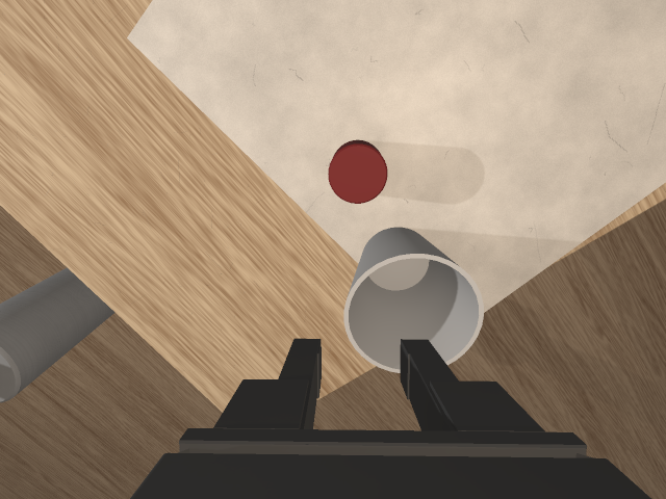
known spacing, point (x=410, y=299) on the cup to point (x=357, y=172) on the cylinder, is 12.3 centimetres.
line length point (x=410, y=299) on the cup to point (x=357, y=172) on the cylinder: 12.3 centimetres
